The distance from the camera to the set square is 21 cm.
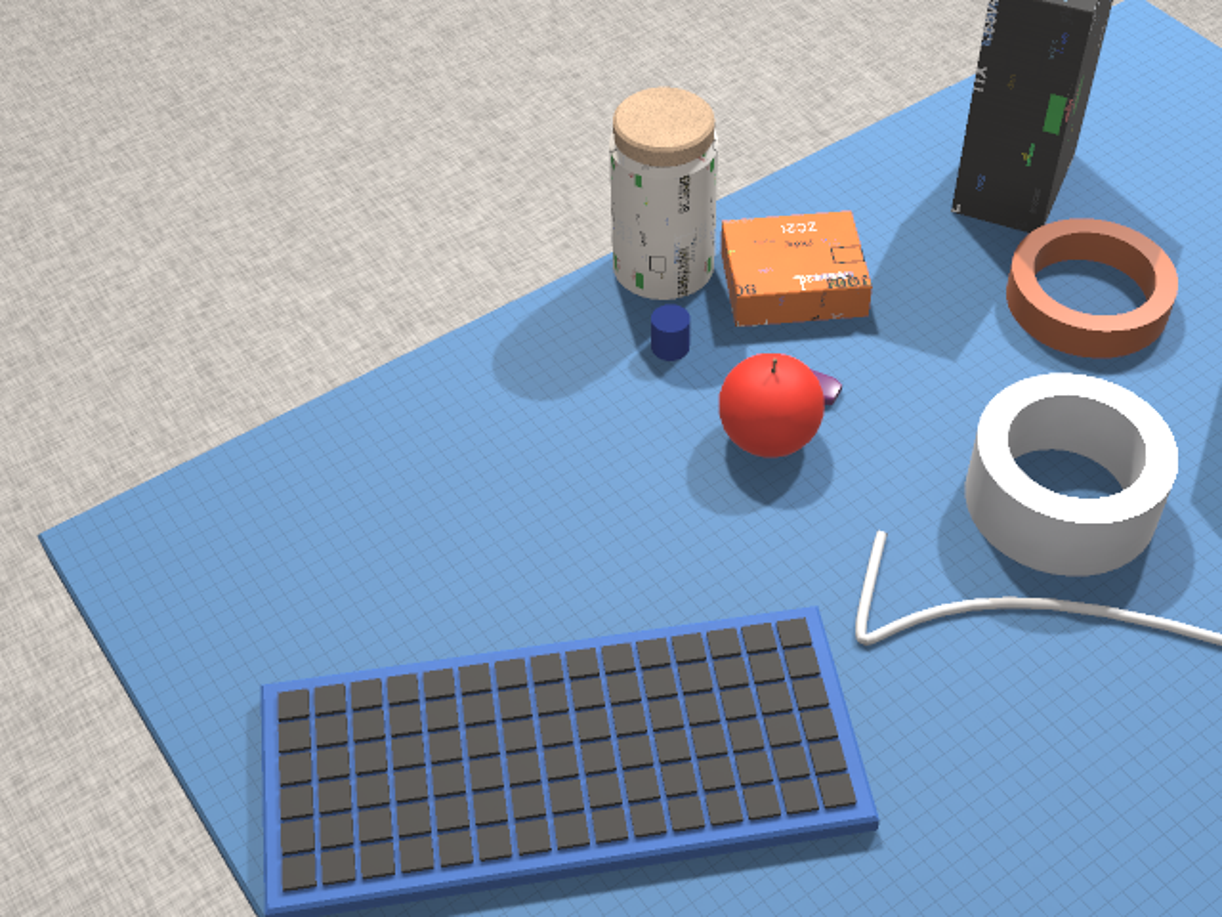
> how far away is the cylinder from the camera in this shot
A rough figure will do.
100 cm
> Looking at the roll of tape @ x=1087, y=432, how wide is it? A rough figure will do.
11 cm
